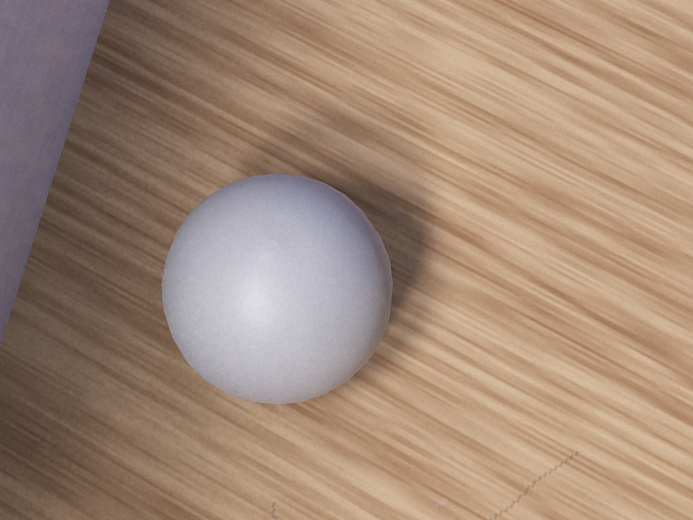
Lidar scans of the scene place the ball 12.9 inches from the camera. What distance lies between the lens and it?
12.9 inches
